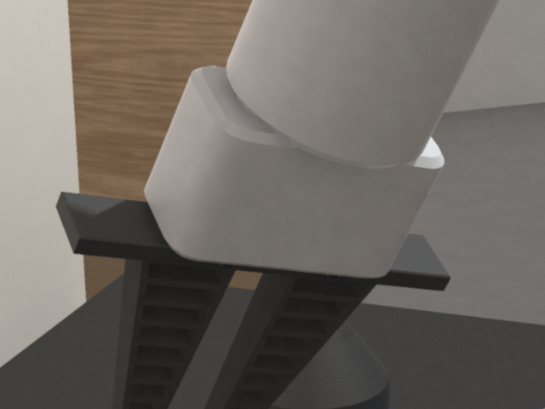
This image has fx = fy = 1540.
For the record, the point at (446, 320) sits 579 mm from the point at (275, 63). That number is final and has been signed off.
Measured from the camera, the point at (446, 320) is 948 mm away.
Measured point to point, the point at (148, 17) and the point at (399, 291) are 779 mm apart.
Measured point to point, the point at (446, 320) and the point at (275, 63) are 579 mm apart.
